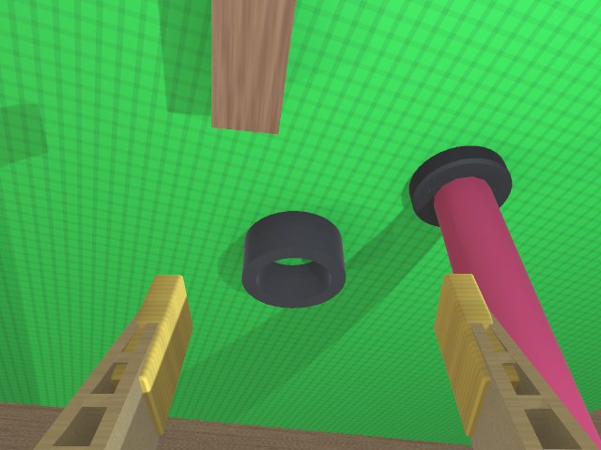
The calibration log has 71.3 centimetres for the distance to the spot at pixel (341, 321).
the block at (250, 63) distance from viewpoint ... 31.6 centimetres
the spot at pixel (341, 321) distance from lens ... 71.3 centimetres
